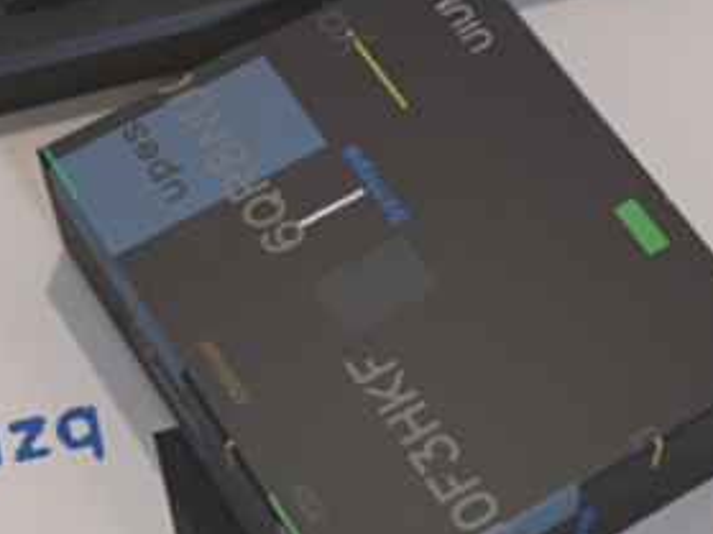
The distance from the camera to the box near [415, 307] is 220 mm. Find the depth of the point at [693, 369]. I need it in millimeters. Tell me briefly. 216 mm.
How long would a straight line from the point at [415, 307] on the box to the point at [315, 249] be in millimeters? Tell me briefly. 13 mm
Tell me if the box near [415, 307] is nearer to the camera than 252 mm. yes
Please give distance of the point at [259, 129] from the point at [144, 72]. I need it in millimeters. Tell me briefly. Straight line: 33 mm.
